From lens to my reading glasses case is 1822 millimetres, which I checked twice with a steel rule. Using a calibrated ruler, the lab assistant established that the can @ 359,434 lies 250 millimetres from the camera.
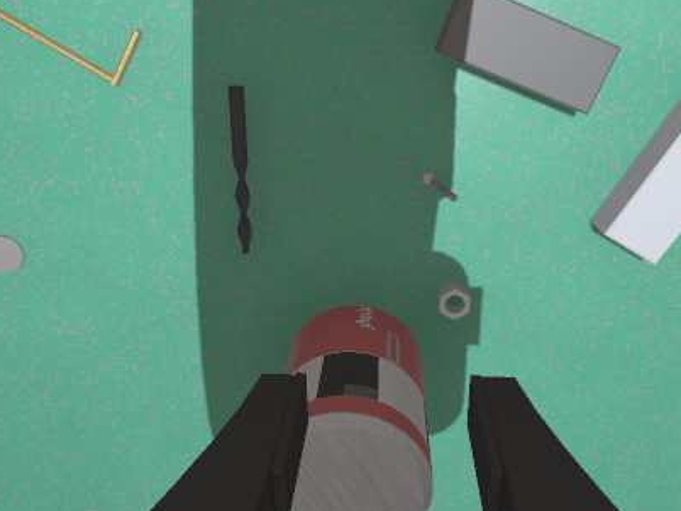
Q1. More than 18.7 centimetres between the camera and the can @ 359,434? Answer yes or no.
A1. Yes.

